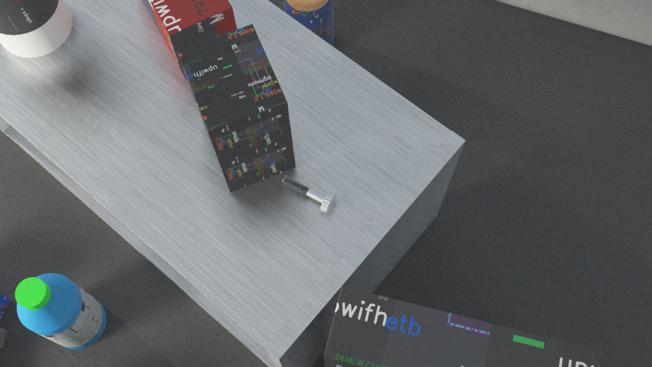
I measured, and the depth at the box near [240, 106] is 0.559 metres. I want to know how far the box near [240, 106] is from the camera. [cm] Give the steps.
Depth = 55.9 cm (given)
So the depth is 55.9 cm.
